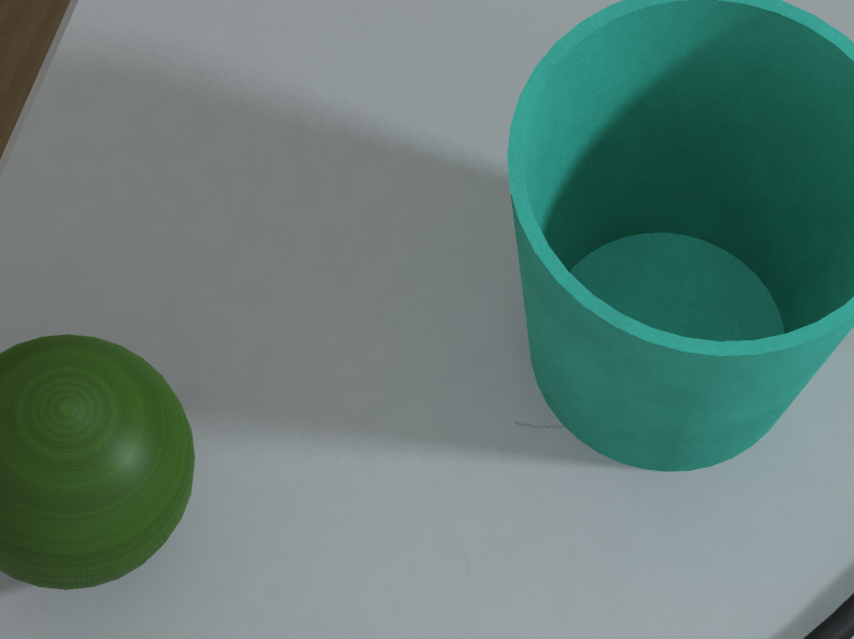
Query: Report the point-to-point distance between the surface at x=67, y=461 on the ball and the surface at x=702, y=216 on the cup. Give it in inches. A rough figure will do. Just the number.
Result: 6
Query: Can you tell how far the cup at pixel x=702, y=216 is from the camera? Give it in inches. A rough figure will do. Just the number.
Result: 35
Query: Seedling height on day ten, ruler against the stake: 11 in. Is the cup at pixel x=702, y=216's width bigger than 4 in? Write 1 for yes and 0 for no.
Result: 0
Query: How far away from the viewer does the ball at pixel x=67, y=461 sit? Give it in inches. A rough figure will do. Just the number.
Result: 32
